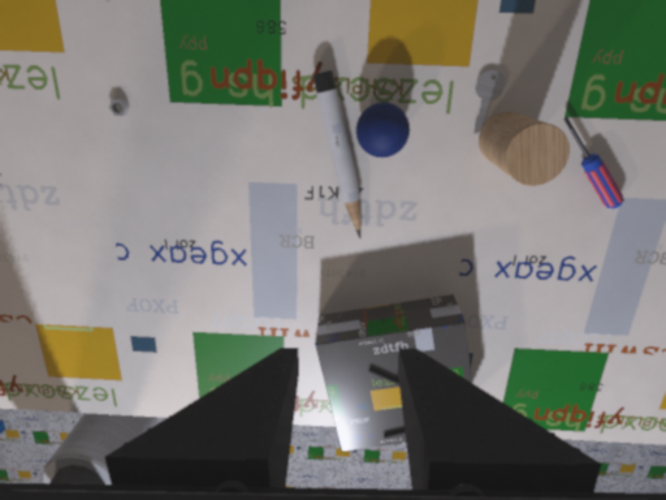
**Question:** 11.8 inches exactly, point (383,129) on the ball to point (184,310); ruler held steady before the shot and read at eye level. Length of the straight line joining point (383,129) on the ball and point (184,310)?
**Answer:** 11.8 inches

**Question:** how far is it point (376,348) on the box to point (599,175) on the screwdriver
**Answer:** 10.4 inches

